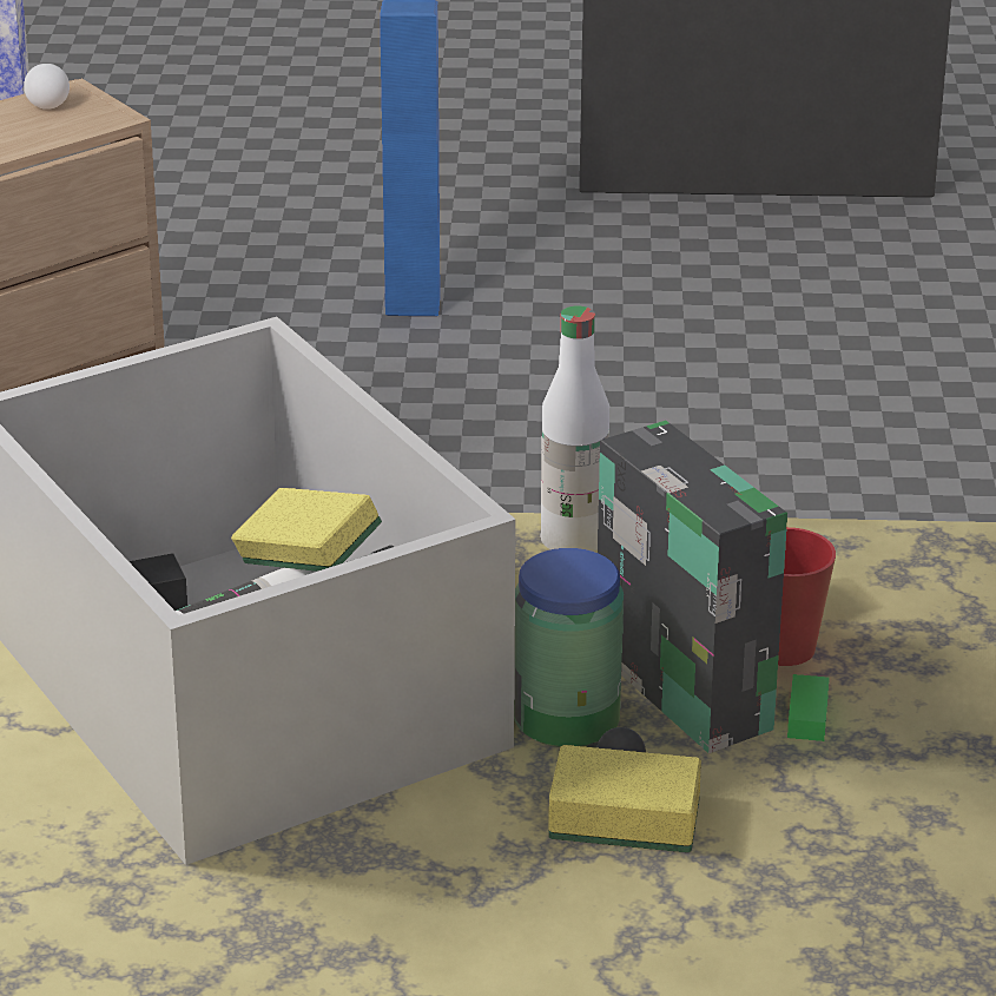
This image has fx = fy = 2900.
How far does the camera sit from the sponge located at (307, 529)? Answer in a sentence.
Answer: The depth at the sponge located at (307, 529) is 233 cm.
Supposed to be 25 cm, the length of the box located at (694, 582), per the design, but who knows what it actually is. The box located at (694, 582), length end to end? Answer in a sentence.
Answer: The overall length of the box located at (694, 582) works out to 24 cm.
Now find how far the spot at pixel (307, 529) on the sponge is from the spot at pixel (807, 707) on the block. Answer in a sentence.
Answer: Measured point to point, the spot at pixel (807, 707) on the block and the spot at pixel (307, 529) on the sponge are 44 cm apart.
